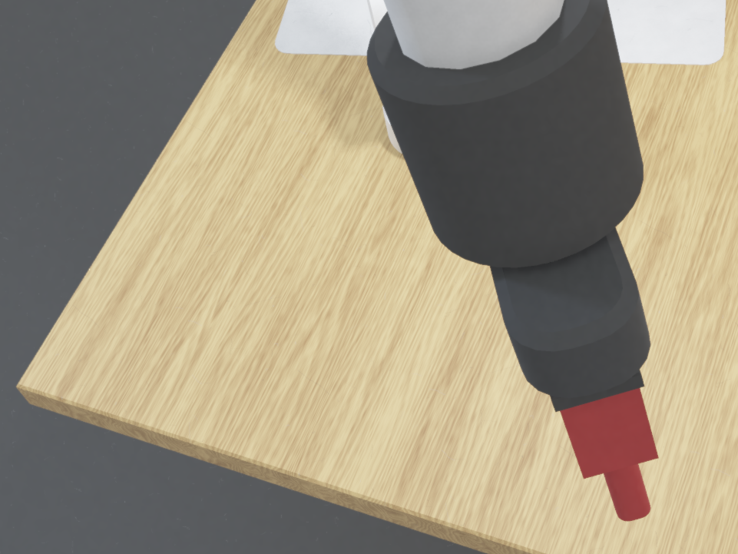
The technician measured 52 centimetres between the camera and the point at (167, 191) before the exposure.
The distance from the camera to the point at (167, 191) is 52 centimetres.
